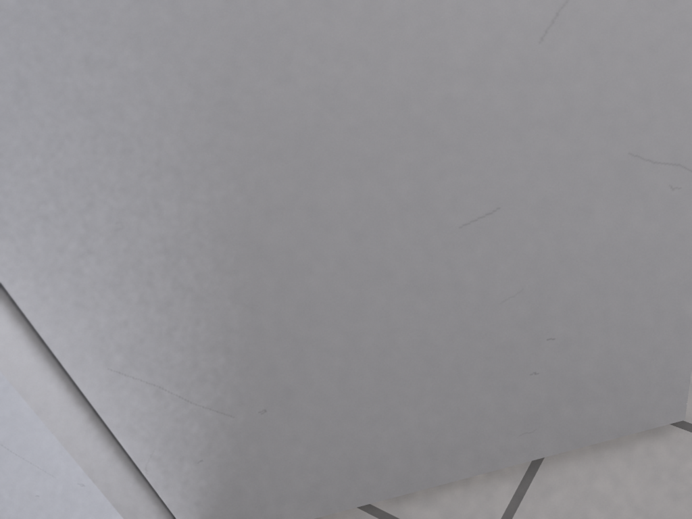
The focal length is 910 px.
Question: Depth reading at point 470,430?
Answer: 20.5 centimetres.

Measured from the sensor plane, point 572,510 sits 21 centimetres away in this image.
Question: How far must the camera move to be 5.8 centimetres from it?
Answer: 15.2 centimetres.

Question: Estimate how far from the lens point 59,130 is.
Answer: 12.8 centimetres.

